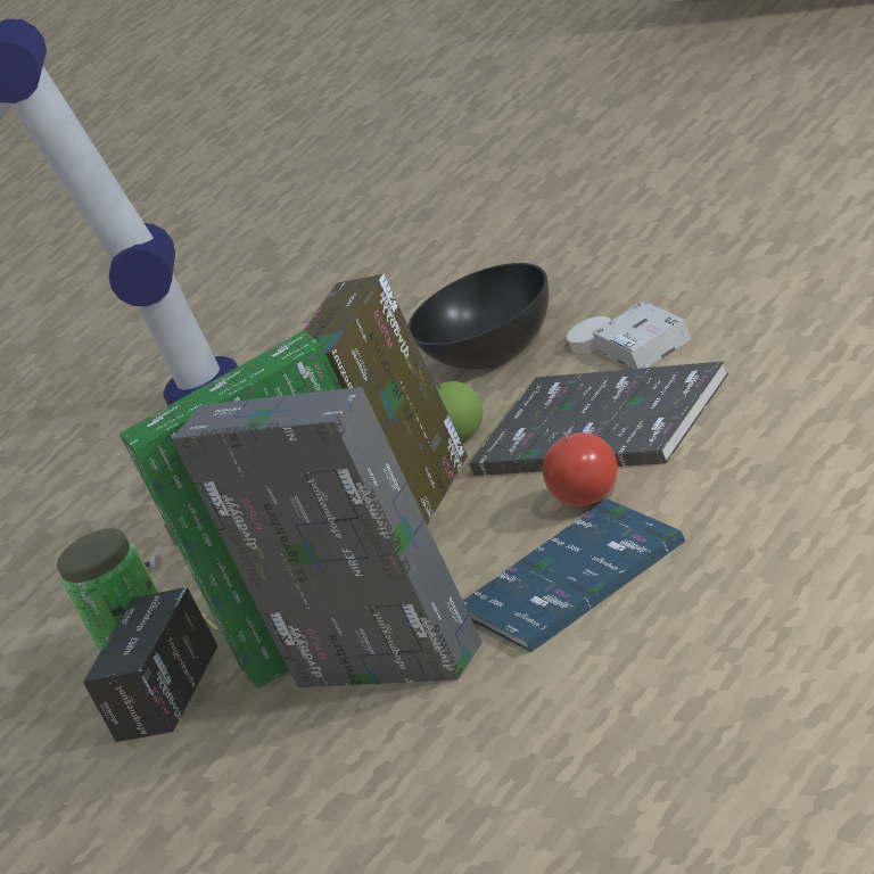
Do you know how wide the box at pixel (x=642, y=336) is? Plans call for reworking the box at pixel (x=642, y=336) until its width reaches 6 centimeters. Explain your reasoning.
Distance from the camera ≈ 317.5 cm
Endpoints: (609, 356), (675, 315)
Apparent size = sqrt((675 - 609)^2 + (356 - 315)^2) = 78 px
Focal length ≈ 3020 px
Physical size = distance from the camera * apparent size / focal length = 317.5 * 78 / 3020 = 8.2 cm
